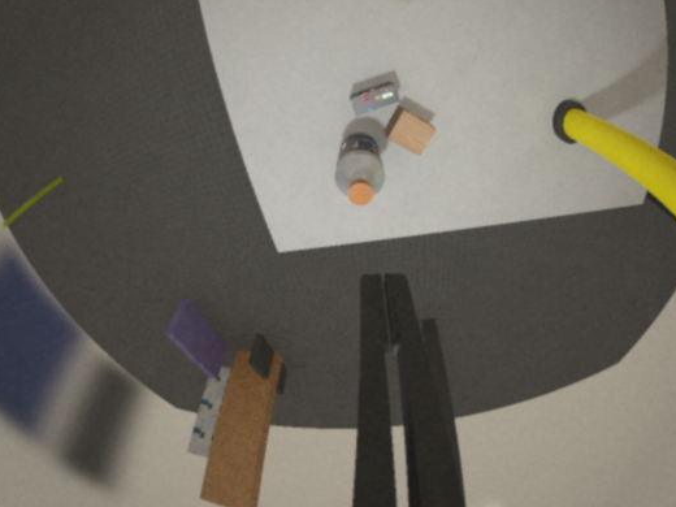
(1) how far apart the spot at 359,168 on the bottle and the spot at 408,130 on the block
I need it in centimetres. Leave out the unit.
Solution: 11.5
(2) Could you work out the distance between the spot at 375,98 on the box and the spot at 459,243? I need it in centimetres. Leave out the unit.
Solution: 130
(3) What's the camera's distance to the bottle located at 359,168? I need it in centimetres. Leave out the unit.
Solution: 33.3
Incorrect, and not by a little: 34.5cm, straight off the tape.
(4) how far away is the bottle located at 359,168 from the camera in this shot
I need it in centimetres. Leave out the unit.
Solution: 34.5
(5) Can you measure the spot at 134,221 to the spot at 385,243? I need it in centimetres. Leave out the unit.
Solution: 169.8
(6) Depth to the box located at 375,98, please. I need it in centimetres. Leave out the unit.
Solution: 35.4
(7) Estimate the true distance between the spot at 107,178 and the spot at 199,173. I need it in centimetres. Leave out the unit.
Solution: 80
